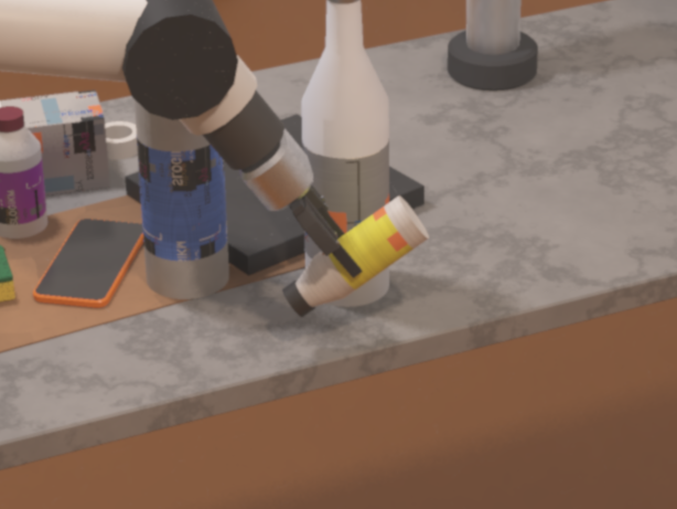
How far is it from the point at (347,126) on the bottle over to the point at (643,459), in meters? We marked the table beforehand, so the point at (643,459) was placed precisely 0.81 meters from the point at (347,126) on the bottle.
0.81

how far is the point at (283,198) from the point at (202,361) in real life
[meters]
0.14

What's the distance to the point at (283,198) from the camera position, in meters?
1.32

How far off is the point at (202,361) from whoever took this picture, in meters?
1.39

